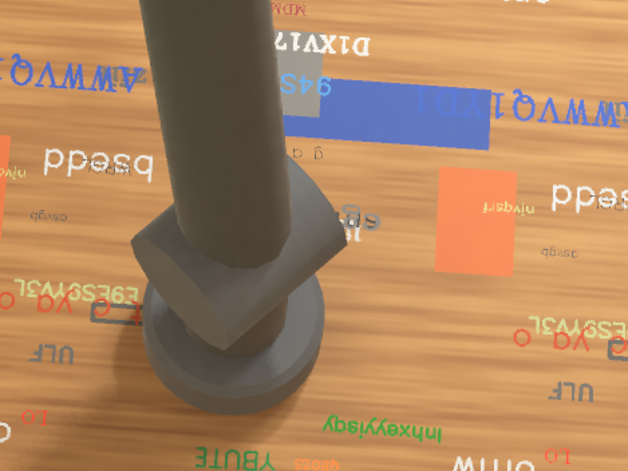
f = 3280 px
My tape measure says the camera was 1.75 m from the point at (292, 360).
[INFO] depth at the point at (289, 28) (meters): 1.86
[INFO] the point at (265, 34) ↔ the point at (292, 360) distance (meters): 0.34
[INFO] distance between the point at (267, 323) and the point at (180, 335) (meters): 0.06
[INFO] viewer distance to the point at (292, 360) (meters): 1.75
